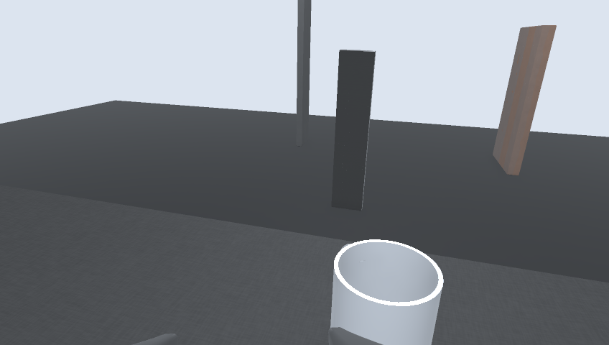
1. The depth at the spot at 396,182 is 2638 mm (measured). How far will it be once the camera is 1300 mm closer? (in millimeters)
1338 mm
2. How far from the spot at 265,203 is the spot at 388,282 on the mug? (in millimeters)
2008 mm
